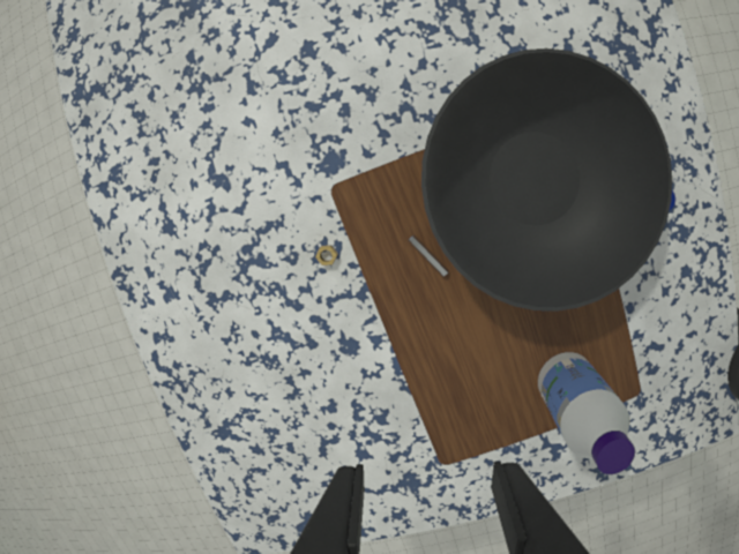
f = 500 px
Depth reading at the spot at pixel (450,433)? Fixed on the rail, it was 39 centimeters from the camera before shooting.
39 centimeters

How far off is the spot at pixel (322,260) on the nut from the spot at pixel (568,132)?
20.4 centimeters

